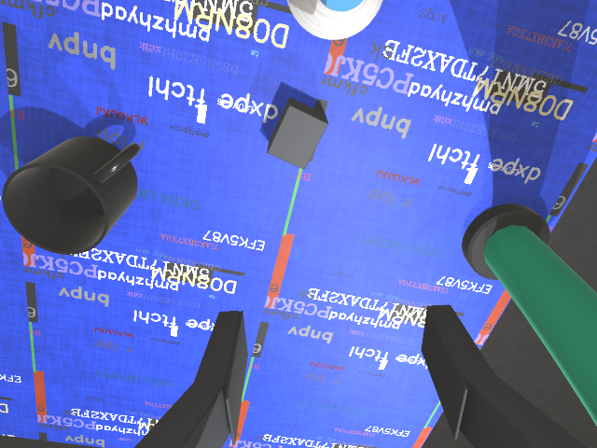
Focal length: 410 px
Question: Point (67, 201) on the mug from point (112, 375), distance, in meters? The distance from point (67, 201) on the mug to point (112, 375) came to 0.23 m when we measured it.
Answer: 0.23 m

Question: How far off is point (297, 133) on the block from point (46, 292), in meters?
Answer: 0.317 m

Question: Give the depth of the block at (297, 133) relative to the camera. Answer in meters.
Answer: 0.321 m

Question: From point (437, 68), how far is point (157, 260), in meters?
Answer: 0.313 m

